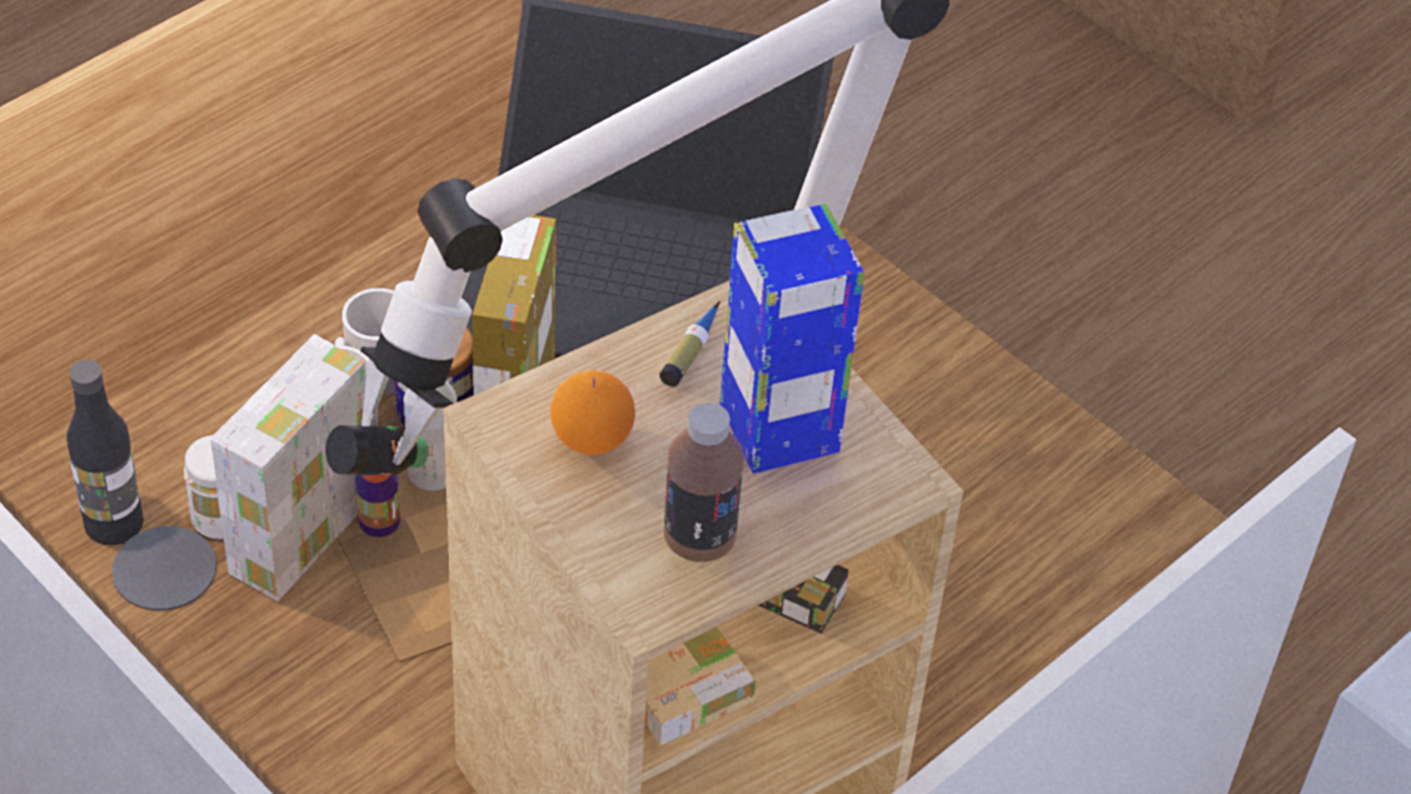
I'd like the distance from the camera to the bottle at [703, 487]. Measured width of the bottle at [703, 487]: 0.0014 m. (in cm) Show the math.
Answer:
0.0014 m can't be right, so I'll go by the picture.
True size: about 5.5 cm
Edge pixels: (666, 479), (741, 484)
Size in pixels = sqrt((741 - 666)^2 + (484 - 479)^2) = 75 px
Focal length: about 2610 px
Depth = focal length * true size / size in pixels = 2610 * 5.5 / 75 = 191.4 cm
